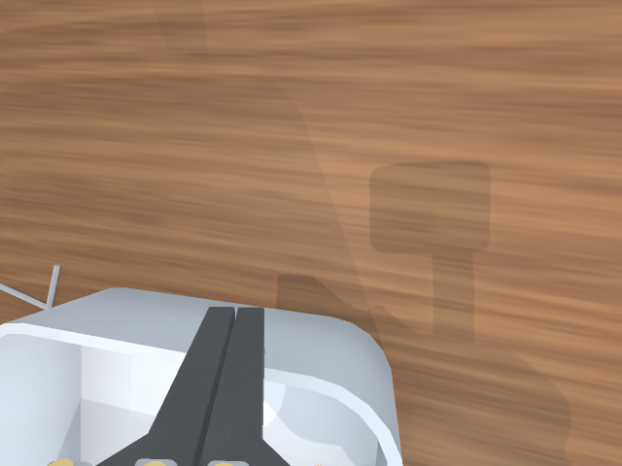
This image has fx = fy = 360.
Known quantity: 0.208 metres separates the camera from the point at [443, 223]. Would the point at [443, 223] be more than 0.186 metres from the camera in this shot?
yes
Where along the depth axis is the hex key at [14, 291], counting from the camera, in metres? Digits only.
0.256
